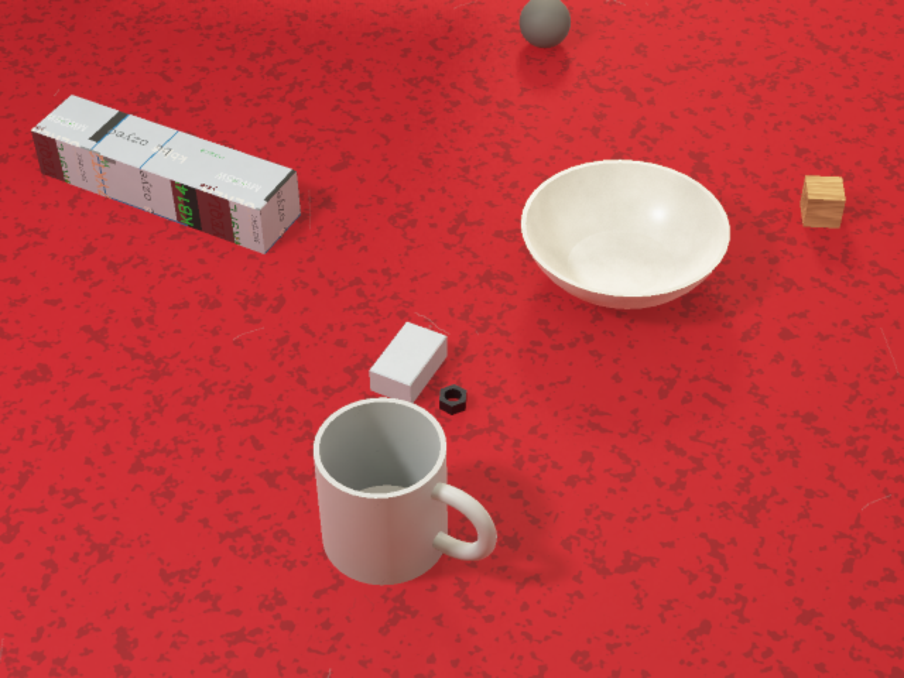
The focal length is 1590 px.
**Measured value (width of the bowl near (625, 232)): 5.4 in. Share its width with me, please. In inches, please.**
5.4 in.

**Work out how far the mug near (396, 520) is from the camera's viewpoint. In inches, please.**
Around 34.2 in.

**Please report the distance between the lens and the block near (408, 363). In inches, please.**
Around 39.6 in.

